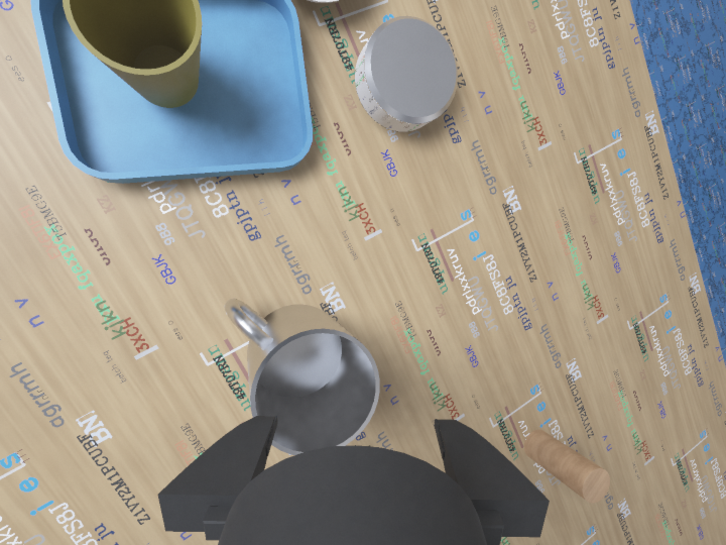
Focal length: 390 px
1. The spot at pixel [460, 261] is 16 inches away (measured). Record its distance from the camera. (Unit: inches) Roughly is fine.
Based on your figure, 16 inches.
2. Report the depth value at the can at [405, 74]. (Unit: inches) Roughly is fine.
Depth: 13 inches.
